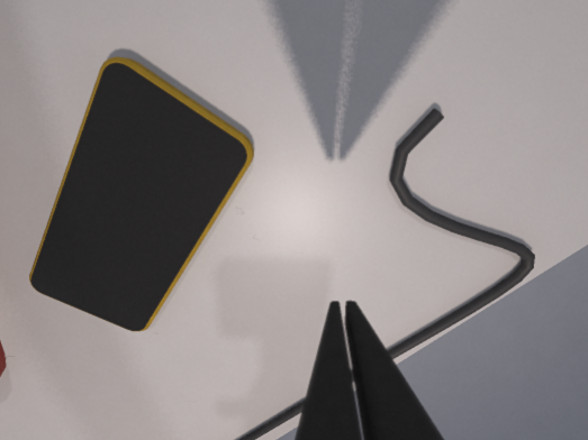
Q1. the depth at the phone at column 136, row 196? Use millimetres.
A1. The phone at column 136, row 196 sits 143mm from the camera.

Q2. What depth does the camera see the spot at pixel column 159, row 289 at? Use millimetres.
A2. In camera coordinates, the spot at pixel column 159, row 289 has a depth of 166mm.

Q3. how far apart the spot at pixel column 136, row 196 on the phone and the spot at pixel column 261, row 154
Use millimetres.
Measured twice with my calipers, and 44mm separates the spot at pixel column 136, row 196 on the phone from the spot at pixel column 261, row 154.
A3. Between the spot at pixel column 136, row 196 on the phone and the spot at pixel column 261, row 154, the distance is 44mm.

